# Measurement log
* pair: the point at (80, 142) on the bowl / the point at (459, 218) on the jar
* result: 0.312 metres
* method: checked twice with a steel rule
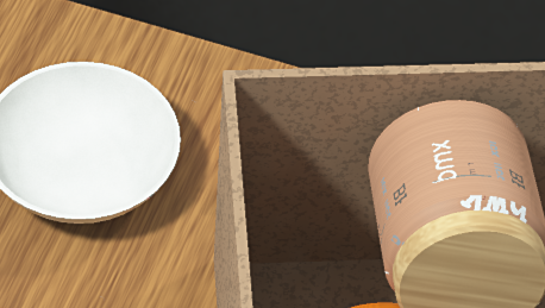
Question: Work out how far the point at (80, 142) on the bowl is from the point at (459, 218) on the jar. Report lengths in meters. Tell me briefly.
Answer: I get 0.312 metres.

